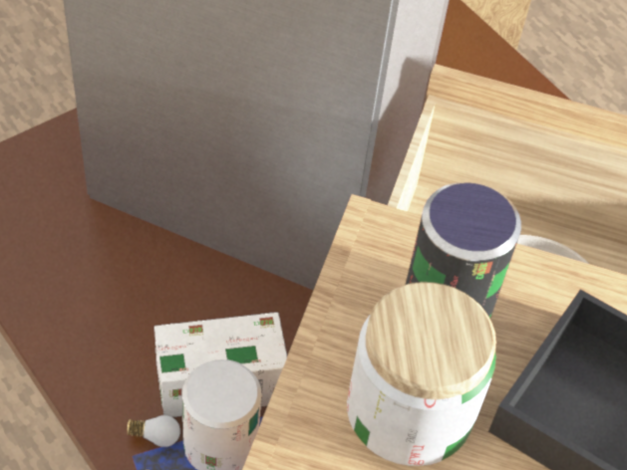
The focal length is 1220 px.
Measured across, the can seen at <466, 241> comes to 2.5 inches.
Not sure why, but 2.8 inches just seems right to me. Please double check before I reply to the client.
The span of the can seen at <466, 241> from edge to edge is 2.5 inches.
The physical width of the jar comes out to 3.4 inches.
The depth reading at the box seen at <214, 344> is 47.6 inches.
